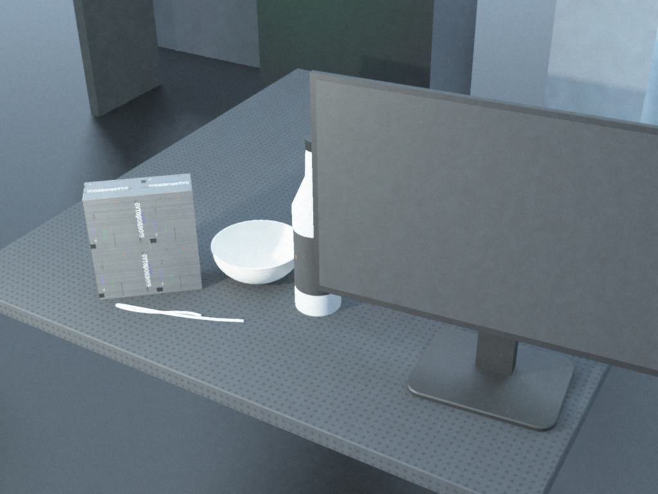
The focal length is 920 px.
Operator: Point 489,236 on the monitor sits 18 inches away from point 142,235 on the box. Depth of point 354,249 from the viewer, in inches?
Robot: 41.9
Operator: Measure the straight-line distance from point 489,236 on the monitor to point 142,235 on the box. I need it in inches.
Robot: 18
